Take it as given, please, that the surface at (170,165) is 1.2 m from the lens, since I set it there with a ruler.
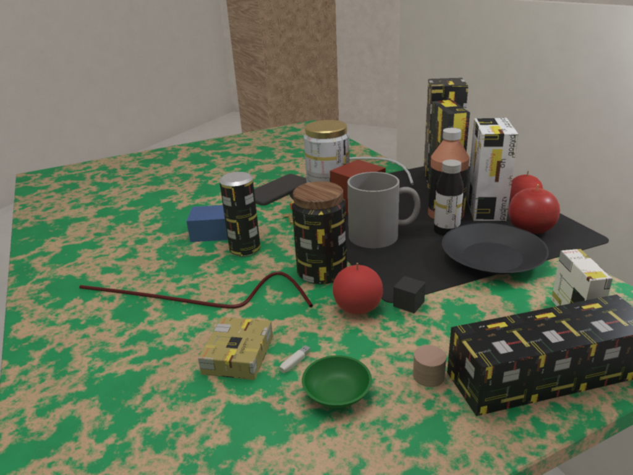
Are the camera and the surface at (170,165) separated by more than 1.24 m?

Nope

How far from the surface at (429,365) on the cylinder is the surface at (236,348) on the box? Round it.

~0.21 m

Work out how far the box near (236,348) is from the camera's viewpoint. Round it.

~0.58 m

